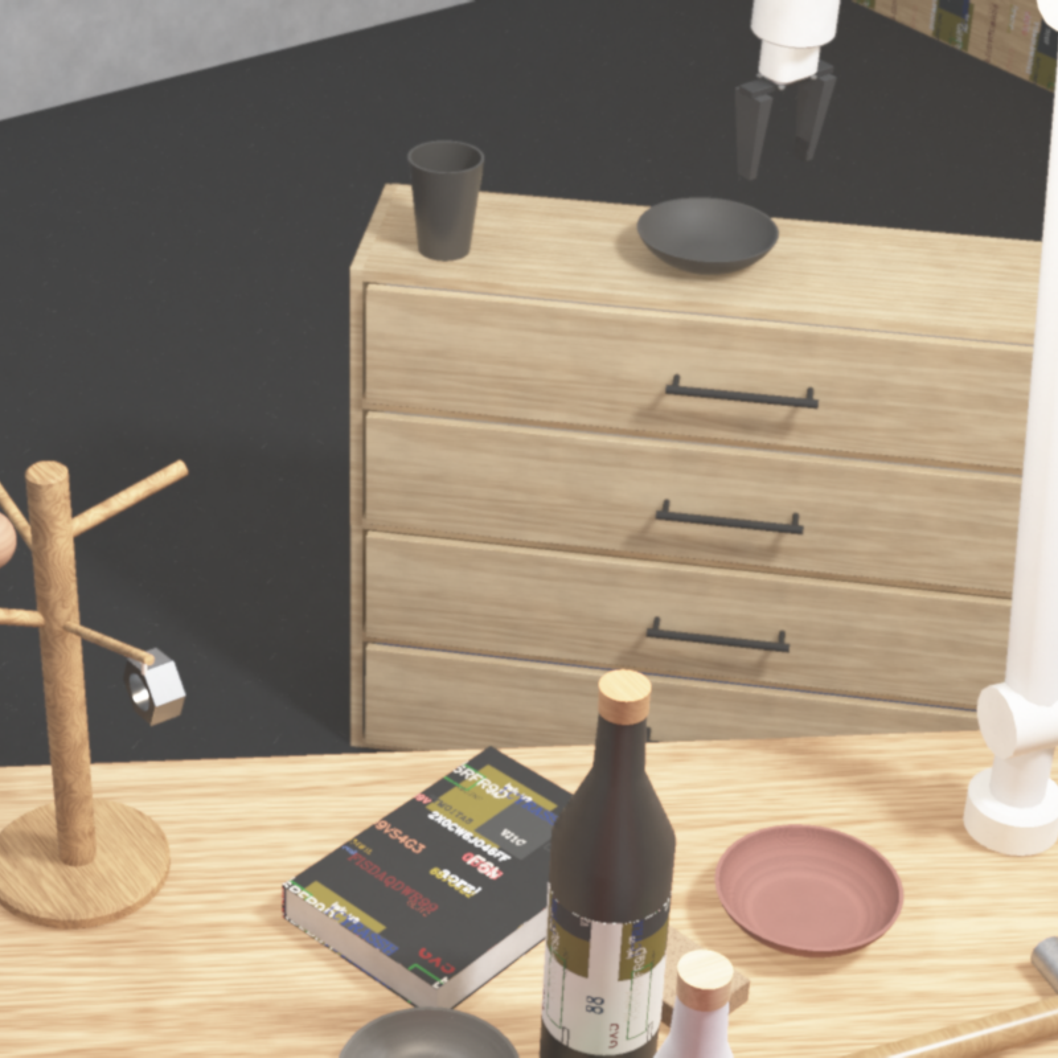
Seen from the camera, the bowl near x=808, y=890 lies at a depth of 1.74 m.
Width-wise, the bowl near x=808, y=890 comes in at 0.13 m.
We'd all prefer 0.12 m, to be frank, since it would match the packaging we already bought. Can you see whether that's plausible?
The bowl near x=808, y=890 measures 0.13 m across.
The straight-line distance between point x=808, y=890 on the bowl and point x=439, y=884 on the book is 0.26 m.
